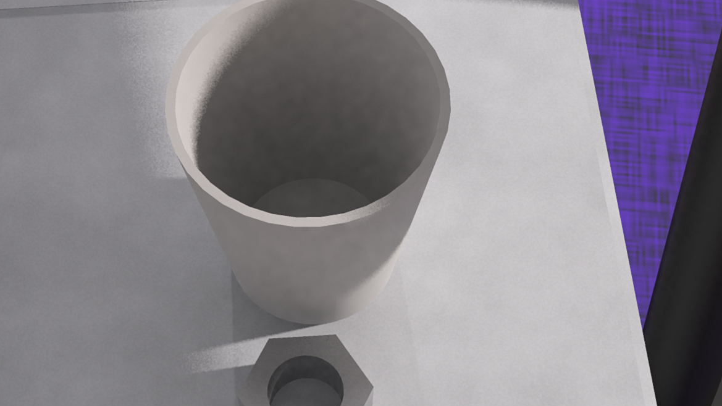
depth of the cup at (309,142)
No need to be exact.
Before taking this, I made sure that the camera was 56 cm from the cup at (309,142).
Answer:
56 cm
